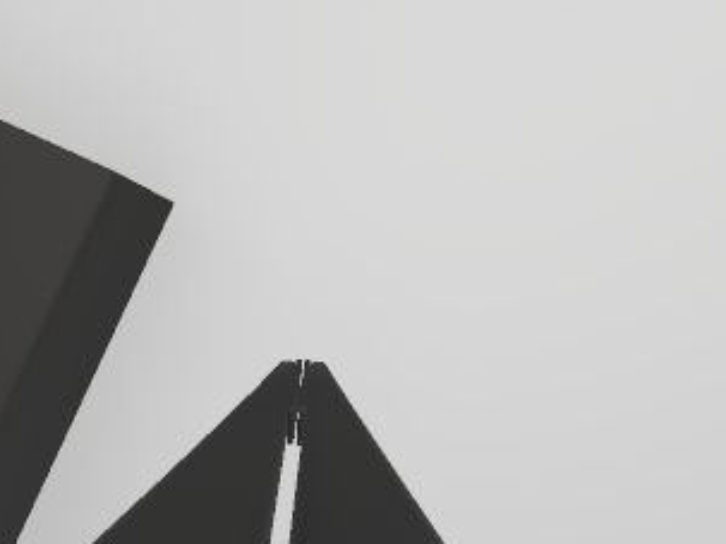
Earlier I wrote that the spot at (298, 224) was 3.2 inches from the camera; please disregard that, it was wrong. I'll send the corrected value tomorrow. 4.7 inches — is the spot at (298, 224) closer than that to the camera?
no
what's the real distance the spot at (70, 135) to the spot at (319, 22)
3 inches
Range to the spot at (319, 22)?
6.3 inches
